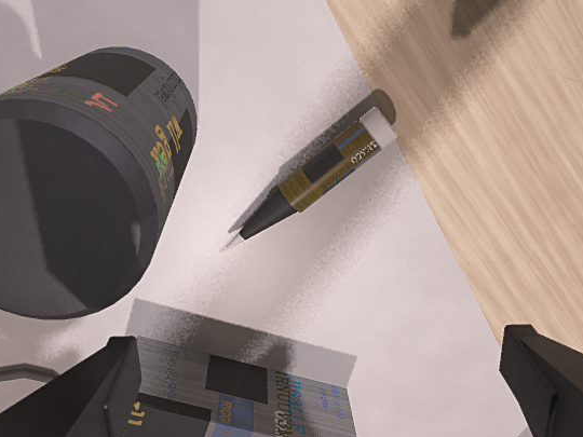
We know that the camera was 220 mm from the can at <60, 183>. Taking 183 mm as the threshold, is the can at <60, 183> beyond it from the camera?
Yes

